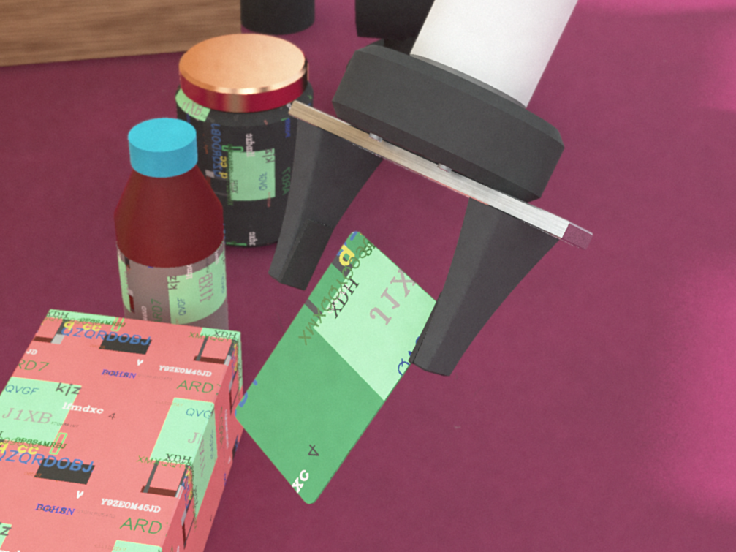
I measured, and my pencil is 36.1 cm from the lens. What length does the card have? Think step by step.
Distance from the camera ≈ 43.0 cm
Edges: (273, 462), (400, 269)
Size in the image = √((400 − 273)² + (462 − 269)²) = 231 px
Focal length ≈ 1200 px
True size = distance from the camera × size in the image ÷ focal length = 43.0 × 231 ÷ 1200 = 8.3 cm
